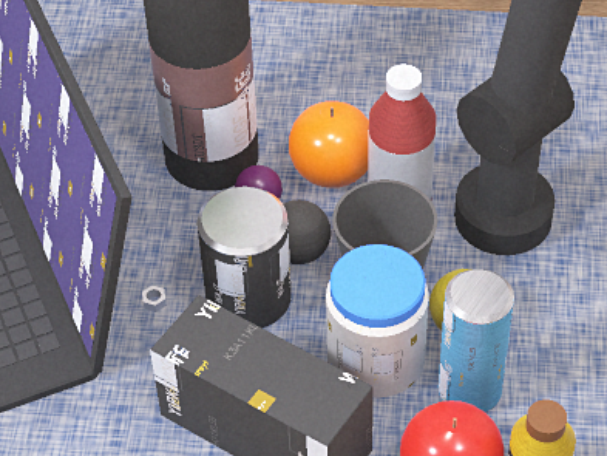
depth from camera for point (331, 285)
Its depth is about 1.274 metres.
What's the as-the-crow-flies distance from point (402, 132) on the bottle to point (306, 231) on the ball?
I'd say 0.118 metres.
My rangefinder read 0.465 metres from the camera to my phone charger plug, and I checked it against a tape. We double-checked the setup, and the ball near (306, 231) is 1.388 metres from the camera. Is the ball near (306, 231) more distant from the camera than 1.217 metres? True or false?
true
